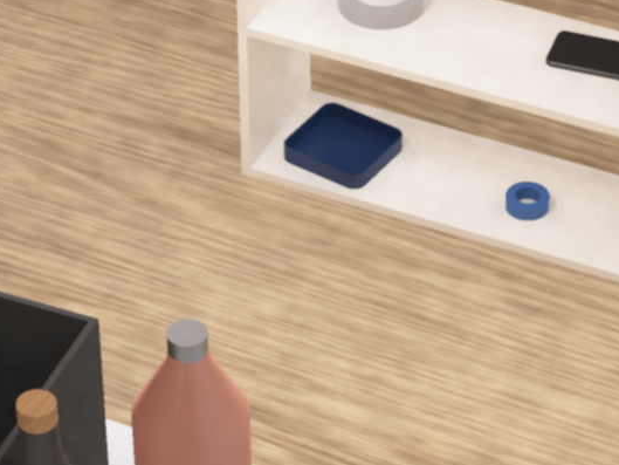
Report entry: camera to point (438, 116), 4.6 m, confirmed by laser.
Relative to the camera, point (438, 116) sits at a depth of 4.6 m.
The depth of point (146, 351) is 4.21 m.
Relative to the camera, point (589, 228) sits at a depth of 4.38 m.
